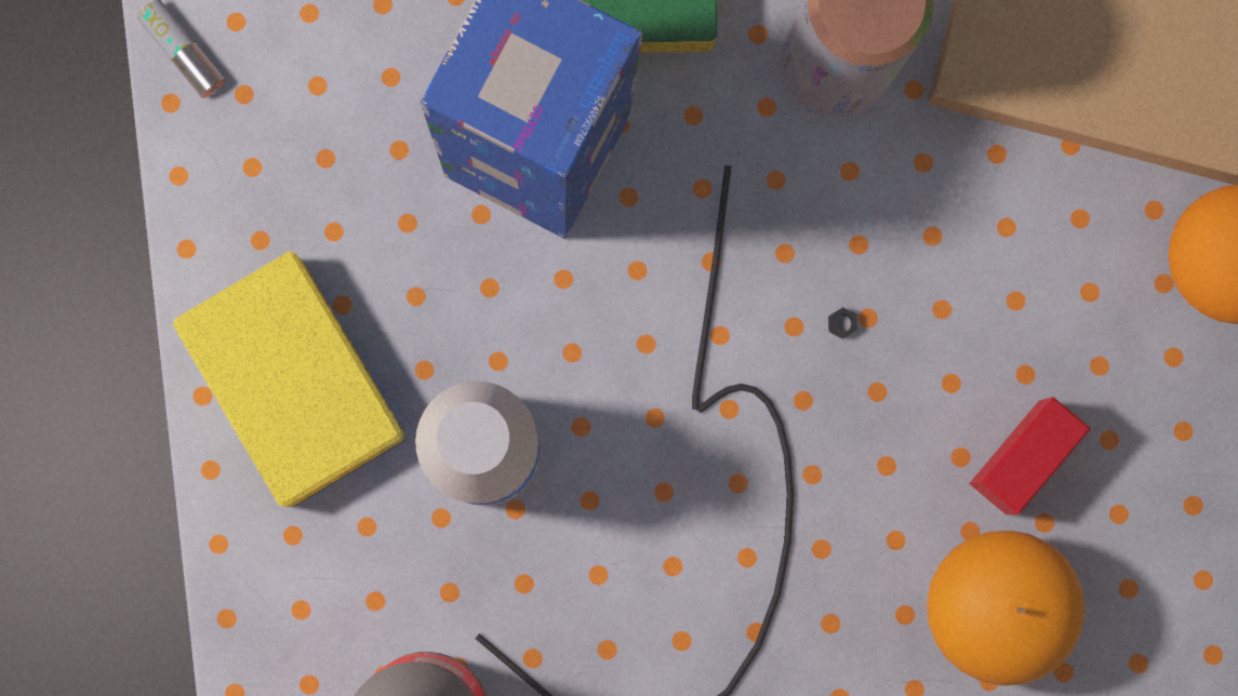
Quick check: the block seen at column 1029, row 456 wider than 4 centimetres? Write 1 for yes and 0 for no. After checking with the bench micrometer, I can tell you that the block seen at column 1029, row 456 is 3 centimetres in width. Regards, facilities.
0

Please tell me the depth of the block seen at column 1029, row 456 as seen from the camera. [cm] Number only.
126

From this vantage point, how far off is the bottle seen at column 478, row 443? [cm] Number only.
114

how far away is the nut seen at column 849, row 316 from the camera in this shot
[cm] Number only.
129

